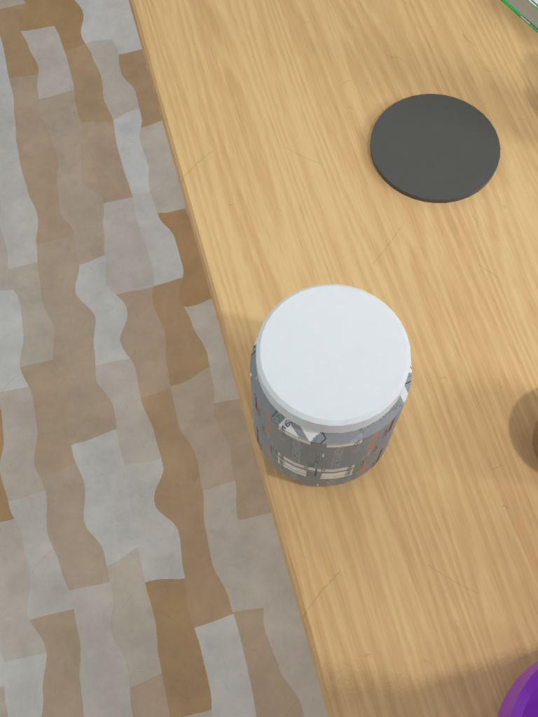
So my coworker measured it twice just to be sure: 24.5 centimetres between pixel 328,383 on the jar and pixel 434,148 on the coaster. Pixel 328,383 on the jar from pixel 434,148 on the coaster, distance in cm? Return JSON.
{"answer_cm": 24.5}

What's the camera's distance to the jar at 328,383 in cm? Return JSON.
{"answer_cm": 40}

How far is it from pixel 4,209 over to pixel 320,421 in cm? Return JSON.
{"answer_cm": 108.1}

